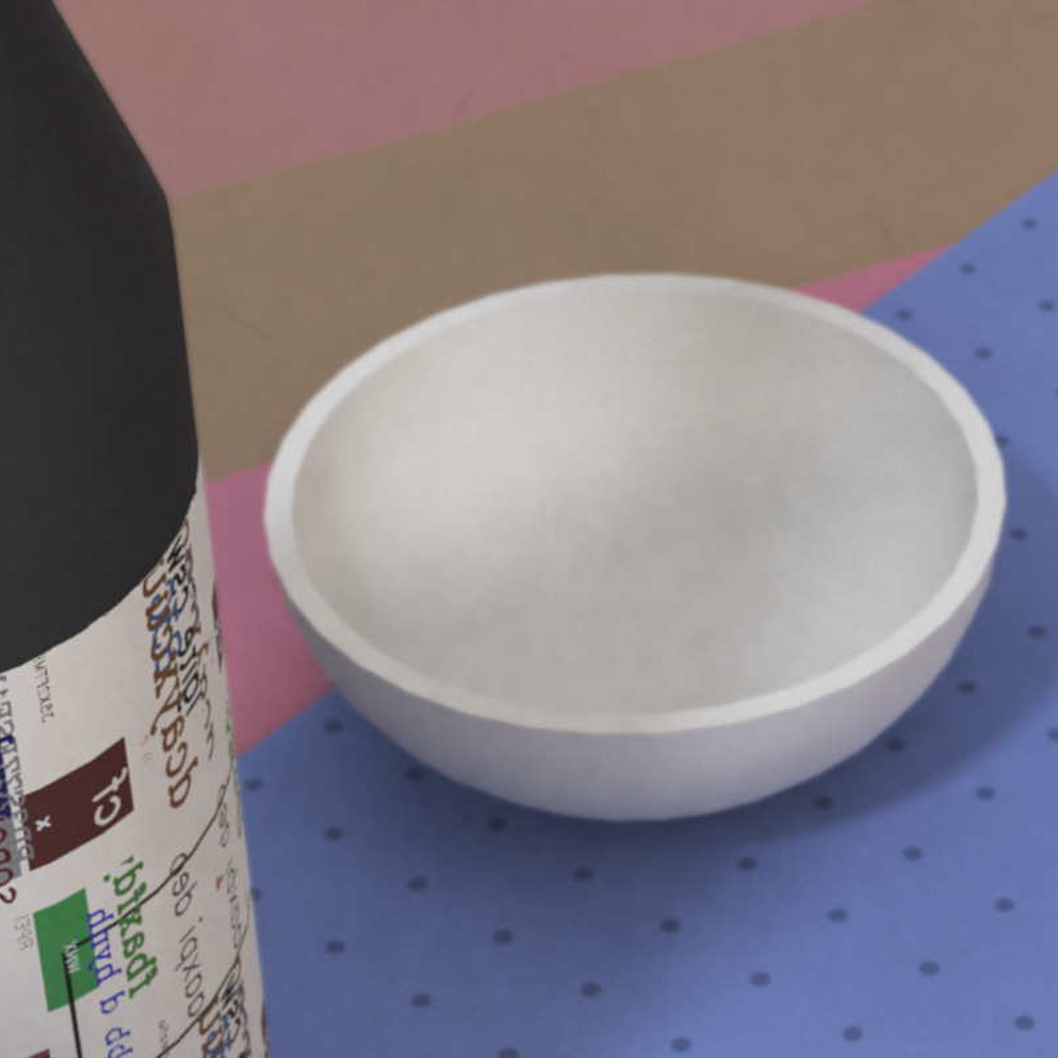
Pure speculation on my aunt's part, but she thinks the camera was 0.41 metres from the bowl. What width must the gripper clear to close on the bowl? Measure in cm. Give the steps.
Depth: about 52.4 cm
Edge pixels: (270, 546), (995, 546)
Apparent span = 995 - 270 = 725 px
Focal length: about 4710 px
Actual span = depth * apparent span / focal length = 52.4 * 725 / 4710 = 8.1 cm
